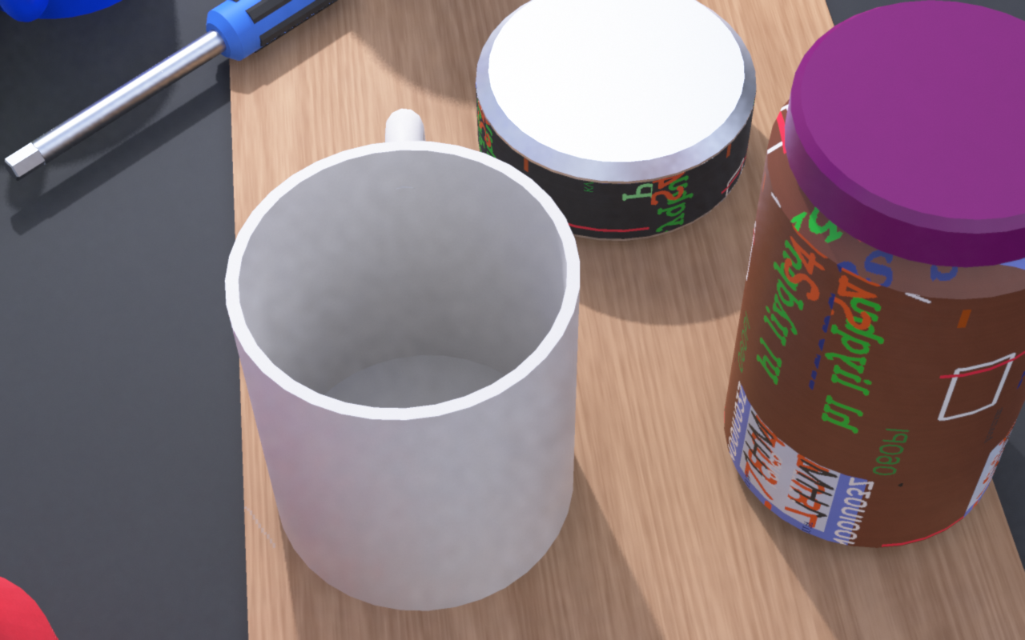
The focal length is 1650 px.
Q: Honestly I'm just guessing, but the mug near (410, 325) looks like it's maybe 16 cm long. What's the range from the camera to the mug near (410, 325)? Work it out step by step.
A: Physical span: about 12.1 cm
Endpoints: (368, 145), (482, 599)
Apparent span = sqrt((482 - 368)^2 + (599 - 145)^2) = 468 px
Depth = focal length * physical span / apparent span = 1650 * 12.1 / 468 = 42.7 cm
